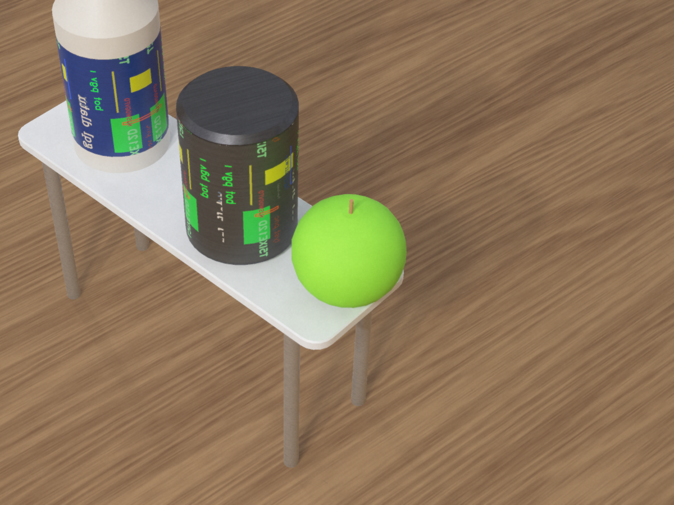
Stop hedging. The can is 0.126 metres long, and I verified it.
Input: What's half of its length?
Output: 0.063 metres
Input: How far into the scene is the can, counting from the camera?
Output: approximately 0.725 metres
